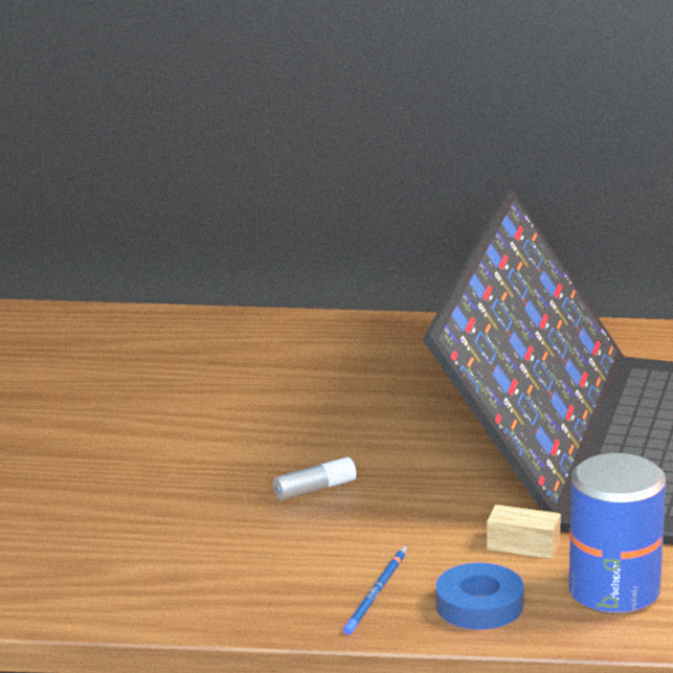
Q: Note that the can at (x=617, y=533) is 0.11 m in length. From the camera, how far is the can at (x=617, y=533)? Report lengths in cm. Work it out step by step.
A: Actual span = 11.0 cm (from the question)
Edges: (612, 614), (619, 454)
Span in the image = √((619 − 612)² + (614 − 454)²) = 160 px
Focal length ≈ 2460 px
Distance from the camera = focal length × actual span ÷ span in the image = 2460 × 11.0 ÷ 160 = 169.1 cm
